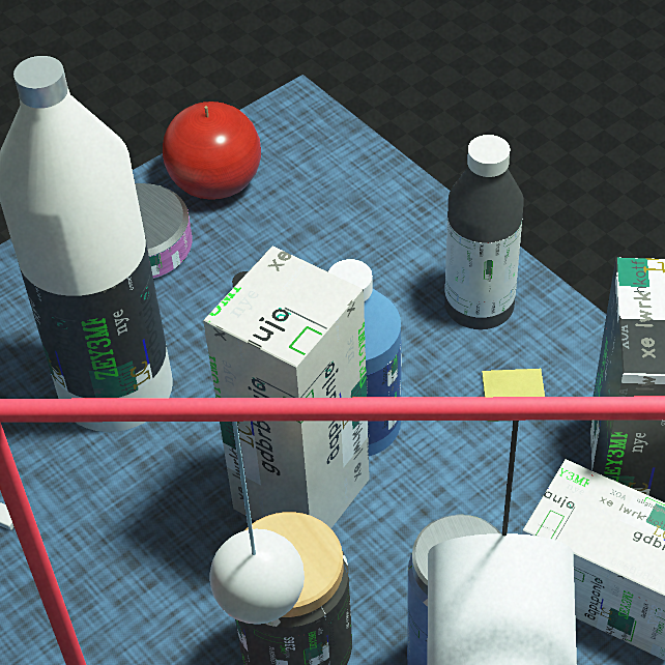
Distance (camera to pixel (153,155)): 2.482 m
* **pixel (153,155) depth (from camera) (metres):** 2.482
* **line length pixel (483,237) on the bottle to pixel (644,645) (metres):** 0.318
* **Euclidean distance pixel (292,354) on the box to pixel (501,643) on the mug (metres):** 0.319
